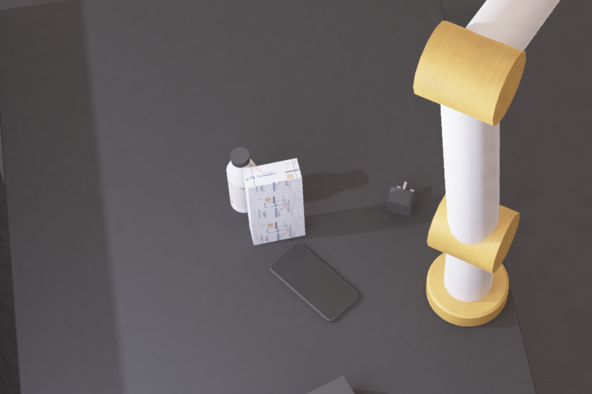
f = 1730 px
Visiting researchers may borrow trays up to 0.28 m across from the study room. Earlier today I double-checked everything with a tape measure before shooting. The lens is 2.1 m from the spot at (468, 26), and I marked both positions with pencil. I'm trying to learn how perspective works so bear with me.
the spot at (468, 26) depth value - 2.1 m.
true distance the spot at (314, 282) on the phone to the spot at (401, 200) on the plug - 0.19 m.
